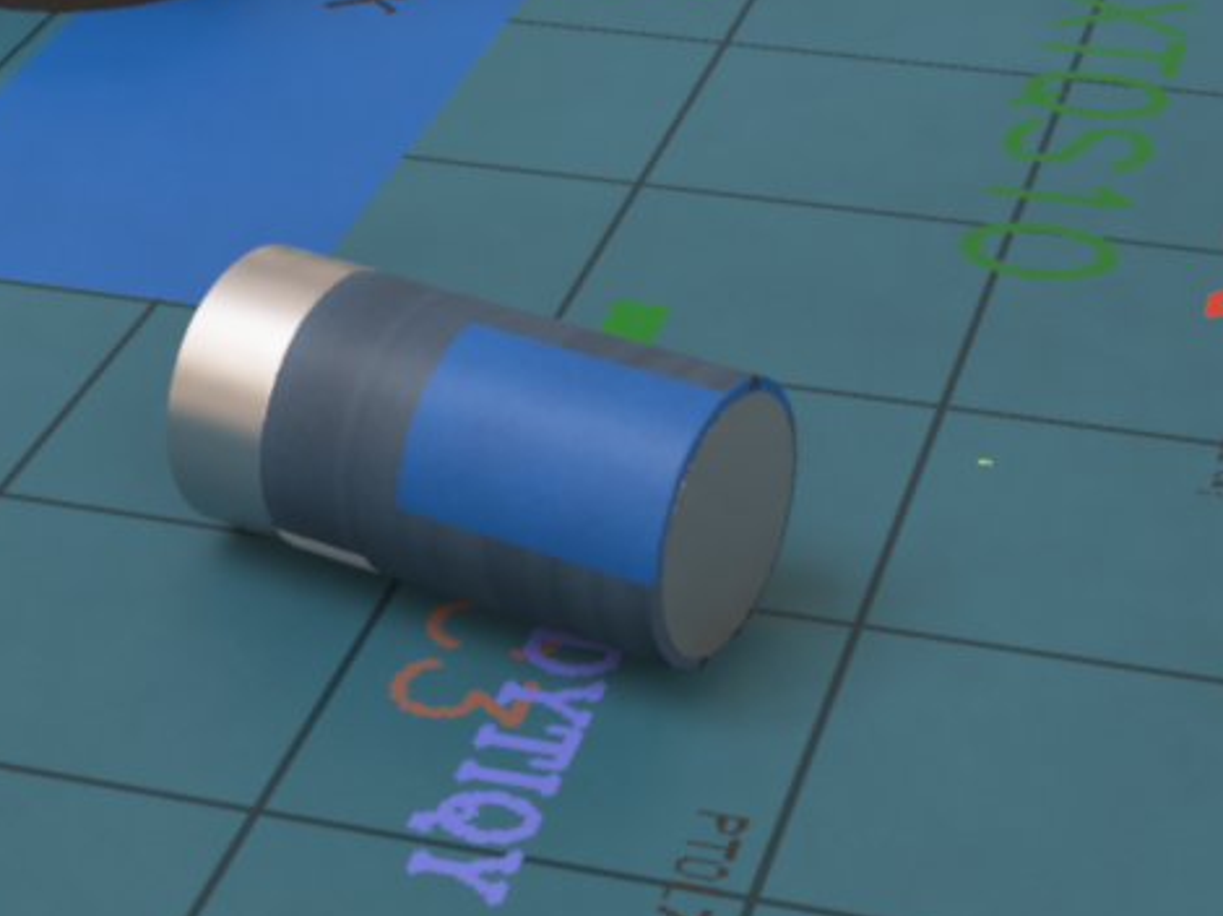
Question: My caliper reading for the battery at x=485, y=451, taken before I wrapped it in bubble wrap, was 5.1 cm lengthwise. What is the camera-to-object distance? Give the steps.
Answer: Real span ≈ 5.1 cm (your figure)
Edges: (175, 366), (780, 539)
Span in the image = √((780 - 175)² + (539 - 366)²) = 629 px
Focal length ≈ 3490 px
Depth = focal length × real span / span in the image = 3490 × 5.1 / 629 = 28.3 cm
